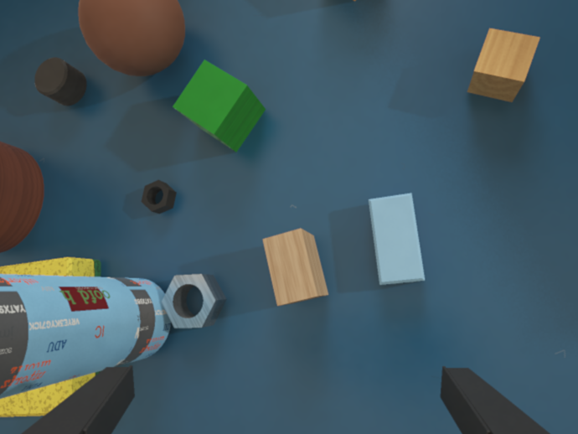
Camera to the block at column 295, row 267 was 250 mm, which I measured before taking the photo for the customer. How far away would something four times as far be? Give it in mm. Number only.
1000
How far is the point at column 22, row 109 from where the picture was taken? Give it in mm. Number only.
379
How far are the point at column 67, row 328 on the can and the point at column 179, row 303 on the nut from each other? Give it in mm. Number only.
95
